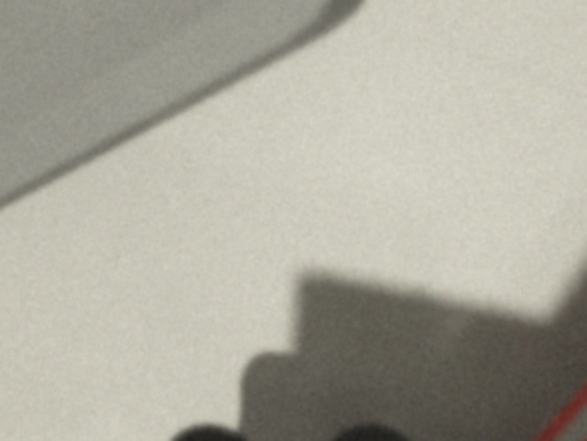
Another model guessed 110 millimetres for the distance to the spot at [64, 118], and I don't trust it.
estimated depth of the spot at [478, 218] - 93 millimetres.
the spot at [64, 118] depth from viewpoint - 92 millimetres.
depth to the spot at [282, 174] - 99 millimetres.
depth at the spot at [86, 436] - 118 millimetres.
